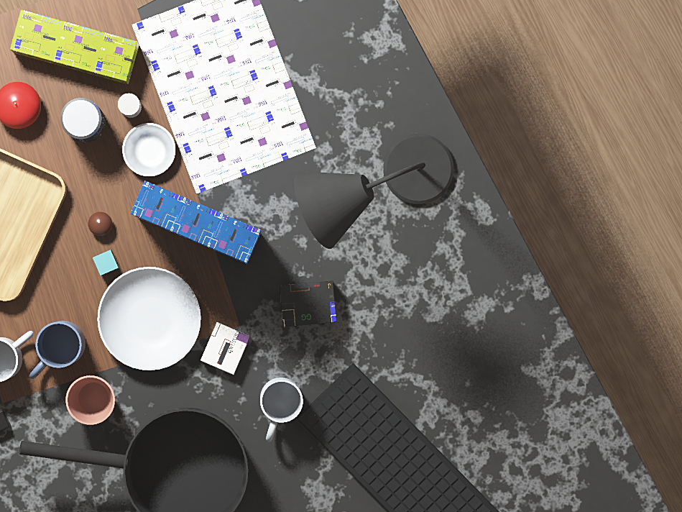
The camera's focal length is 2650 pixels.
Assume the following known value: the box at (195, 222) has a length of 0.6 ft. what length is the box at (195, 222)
According to the information above, 0.6 ft.
